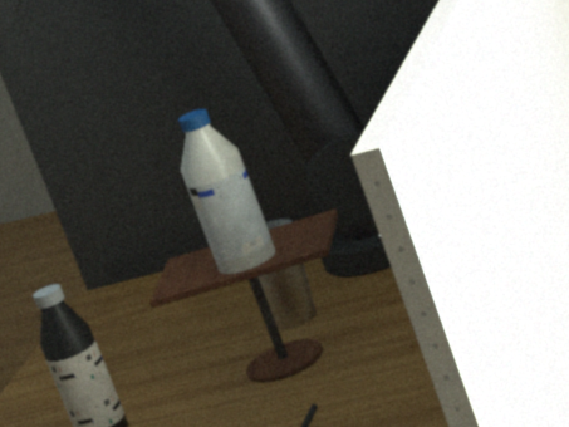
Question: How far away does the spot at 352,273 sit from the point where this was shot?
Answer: 2.42 m.

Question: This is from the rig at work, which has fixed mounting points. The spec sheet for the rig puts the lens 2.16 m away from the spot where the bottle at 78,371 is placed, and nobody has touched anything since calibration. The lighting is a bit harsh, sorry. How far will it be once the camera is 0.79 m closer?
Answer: 1.37 m.

